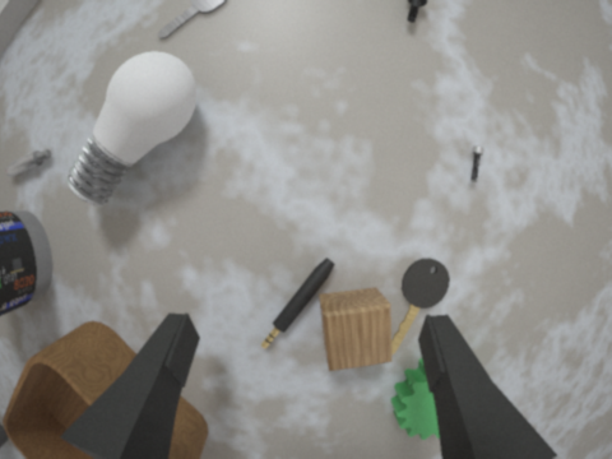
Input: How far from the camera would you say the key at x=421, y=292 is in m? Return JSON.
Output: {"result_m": 0.147}
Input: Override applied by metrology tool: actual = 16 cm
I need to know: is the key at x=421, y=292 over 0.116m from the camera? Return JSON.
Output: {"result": true}
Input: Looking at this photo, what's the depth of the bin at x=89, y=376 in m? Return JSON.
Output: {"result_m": 0.12}
